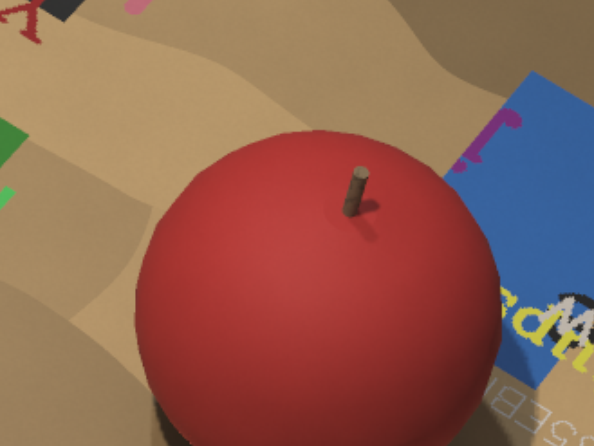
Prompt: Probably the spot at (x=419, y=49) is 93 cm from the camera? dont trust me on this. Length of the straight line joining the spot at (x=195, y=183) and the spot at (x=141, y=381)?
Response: I'd say 4.3 cm.

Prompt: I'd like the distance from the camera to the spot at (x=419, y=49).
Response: Depth: 101 cm.

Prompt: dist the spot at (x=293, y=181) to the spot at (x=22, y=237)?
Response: About 7 cm, straight-line.

